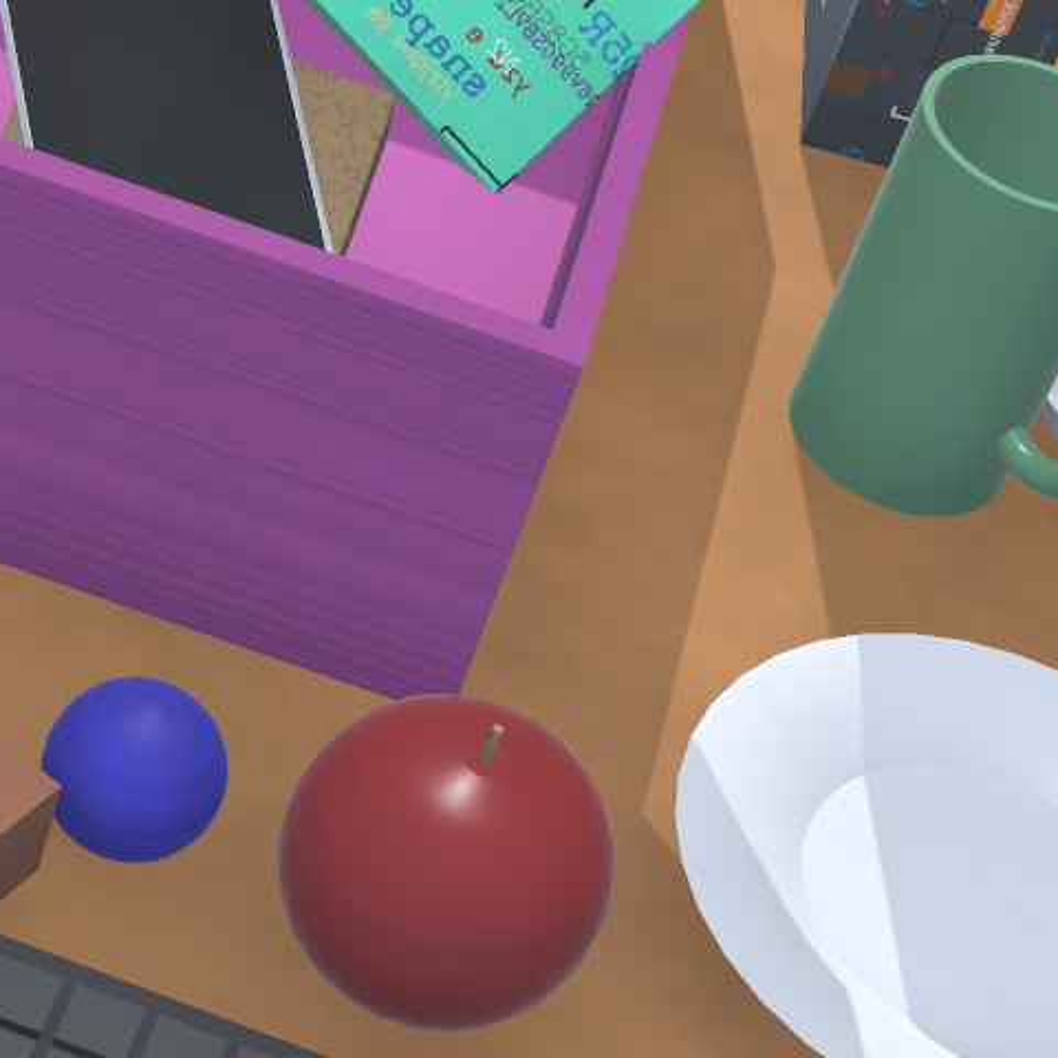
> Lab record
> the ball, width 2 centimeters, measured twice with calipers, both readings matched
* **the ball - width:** 2 centimeters.
